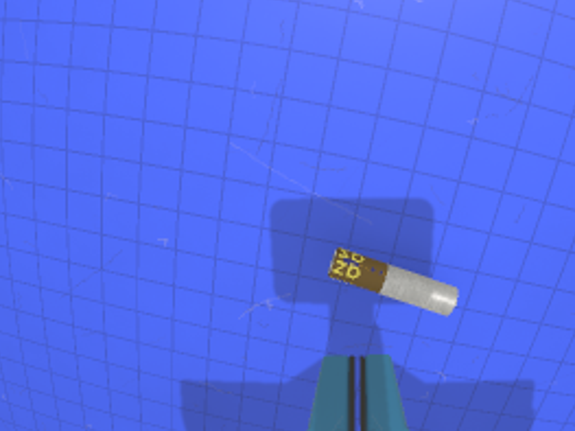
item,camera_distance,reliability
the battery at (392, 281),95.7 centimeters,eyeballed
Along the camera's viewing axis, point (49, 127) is 19.1 centimeters out.
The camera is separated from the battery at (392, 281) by 17.9 centimeters.
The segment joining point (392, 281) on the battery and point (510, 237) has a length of 4.3 centimeters.
